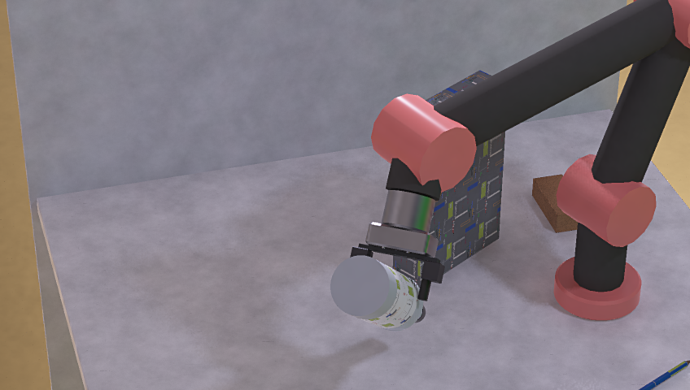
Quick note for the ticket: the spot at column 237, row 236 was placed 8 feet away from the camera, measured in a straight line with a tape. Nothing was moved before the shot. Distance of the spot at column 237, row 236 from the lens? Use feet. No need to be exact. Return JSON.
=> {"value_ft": 8}
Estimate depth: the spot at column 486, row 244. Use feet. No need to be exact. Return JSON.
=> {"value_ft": 8}
